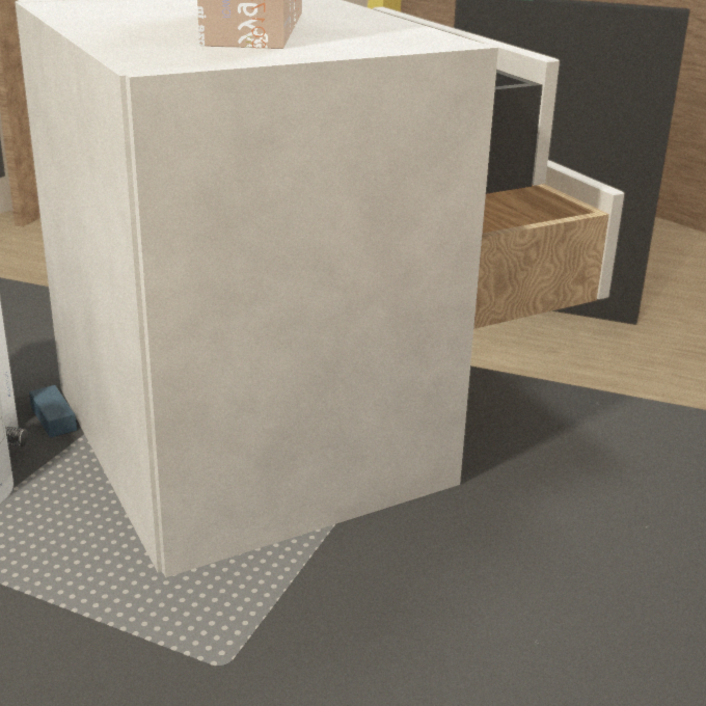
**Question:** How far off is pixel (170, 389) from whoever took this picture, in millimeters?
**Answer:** 676 mm

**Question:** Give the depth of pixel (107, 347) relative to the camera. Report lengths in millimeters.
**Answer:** 752 mm

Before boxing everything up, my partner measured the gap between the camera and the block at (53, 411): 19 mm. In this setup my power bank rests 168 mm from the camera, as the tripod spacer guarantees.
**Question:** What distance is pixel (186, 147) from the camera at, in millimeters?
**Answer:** 605 mm

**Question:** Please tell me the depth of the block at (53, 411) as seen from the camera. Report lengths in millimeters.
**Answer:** Roughly 912 mm. The 19 mm figure must have the wrong number or unit.

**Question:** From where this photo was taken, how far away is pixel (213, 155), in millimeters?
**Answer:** 616 mm

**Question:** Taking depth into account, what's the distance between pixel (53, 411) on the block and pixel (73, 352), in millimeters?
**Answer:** 65 mm

